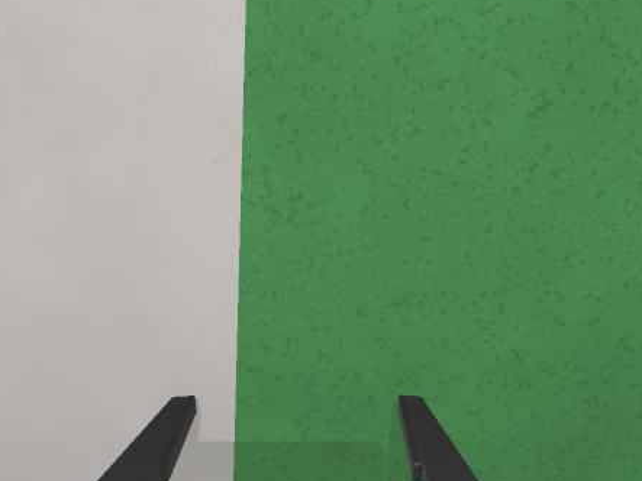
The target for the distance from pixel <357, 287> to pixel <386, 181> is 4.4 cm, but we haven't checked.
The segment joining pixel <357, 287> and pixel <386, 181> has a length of 3.5 cm.
